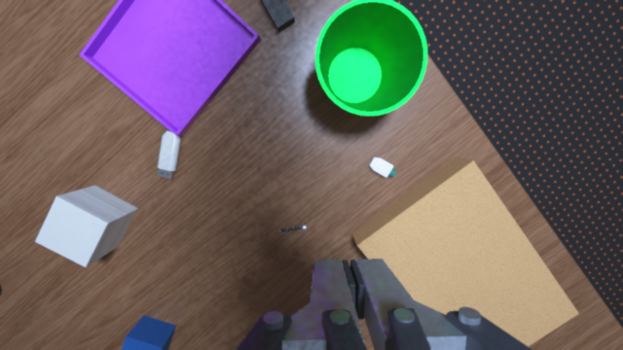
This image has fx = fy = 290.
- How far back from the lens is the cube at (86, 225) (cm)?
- 27.1 centimeters
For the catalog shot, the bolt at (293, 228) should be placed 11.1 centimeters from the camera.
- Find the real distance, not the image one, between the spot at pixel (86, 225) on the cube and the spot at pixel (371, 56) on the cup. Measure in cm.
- 31.7 centimeters
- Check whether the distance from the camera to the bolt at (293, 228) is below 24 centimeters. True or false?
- false
